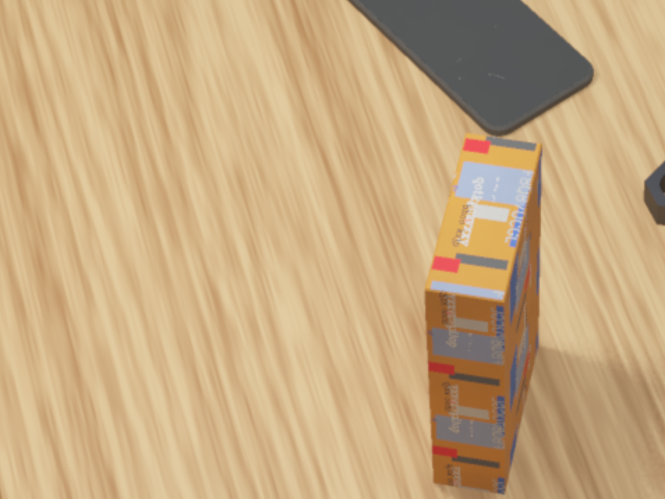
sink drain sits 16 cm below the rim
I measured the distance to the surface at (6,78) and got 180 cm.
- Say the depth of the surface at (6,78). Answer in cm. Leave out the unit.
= 180
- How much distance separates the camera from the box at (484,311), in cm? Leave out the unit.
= 140
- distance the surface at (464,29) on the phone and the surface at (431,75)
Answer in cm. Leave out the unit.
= 5
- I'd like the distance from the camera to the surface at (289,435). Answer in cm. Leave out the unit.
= 159
